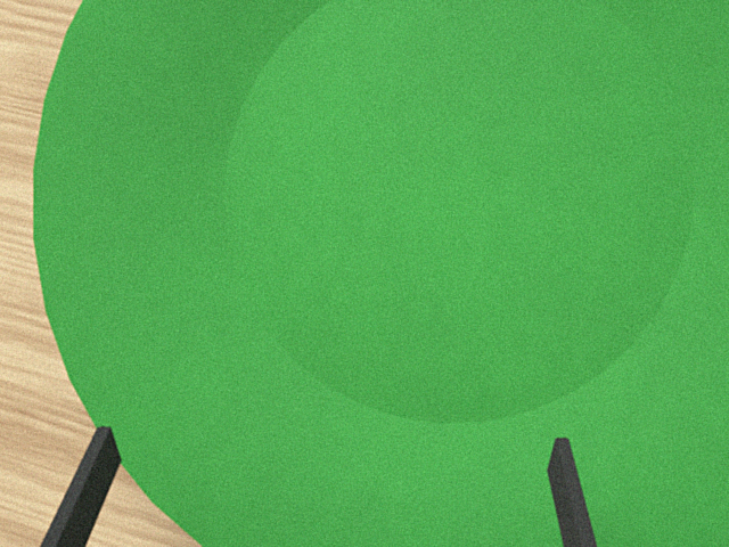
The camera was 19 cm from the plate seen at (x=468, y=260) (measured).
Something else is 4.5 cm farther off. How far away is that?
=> 23.5 cm
